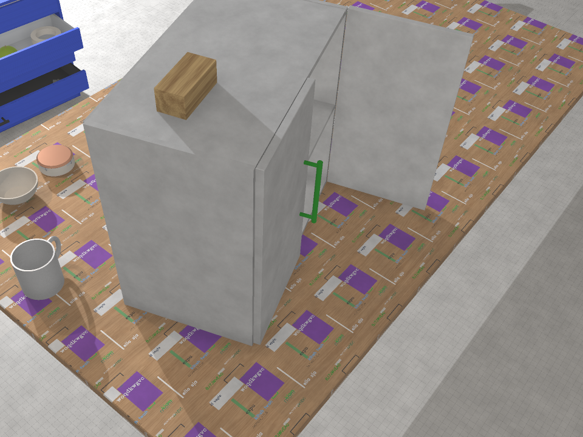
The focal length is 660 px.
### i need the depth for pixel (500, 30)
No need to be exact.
216 cm

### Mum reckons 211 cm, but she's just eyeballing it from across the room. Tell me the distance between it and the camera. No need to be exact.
216 cm

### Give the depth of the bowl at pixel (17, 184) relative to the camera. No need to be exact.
157 cm

